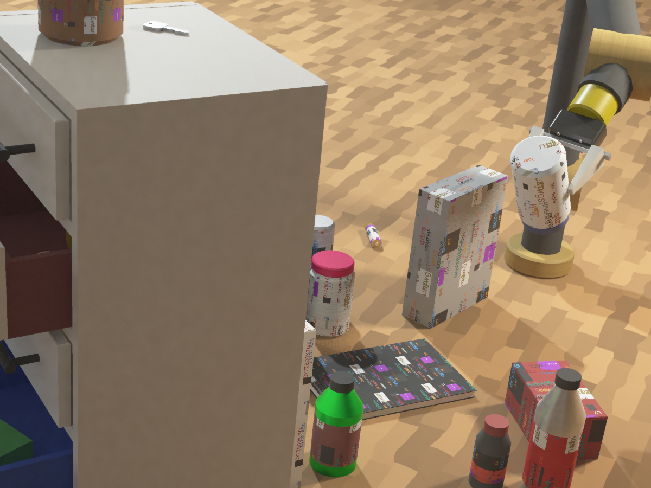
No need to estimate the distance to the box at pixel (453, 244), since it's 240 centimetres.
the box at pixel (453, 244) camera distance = 240 centimetres
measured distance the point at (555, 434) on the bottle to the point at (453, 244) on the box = 61 centimetres
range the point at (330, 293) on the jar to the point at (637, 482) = 69 centimetres
